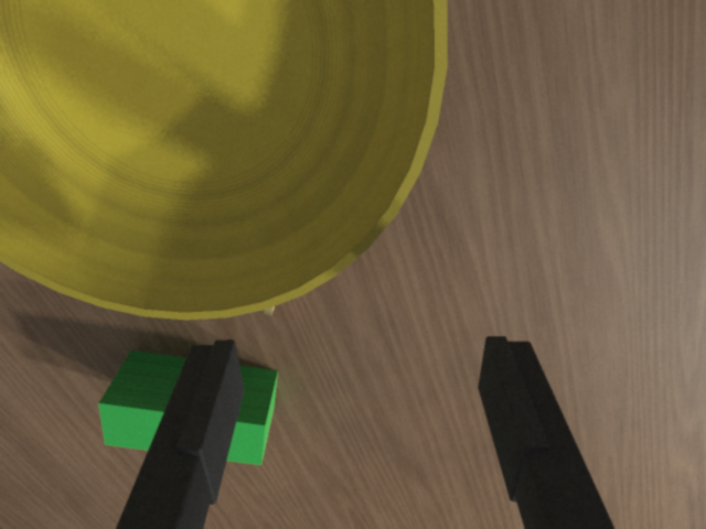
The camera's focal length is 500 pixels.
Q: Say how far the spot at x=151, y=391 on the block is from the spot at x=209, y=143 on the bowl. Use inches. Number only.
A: 4.1
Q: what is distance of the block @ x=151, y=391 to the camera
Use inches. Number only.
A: 7.8
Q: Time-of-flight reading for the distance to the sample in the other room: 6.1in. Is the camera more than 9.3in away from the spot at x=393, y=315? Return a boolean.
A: False
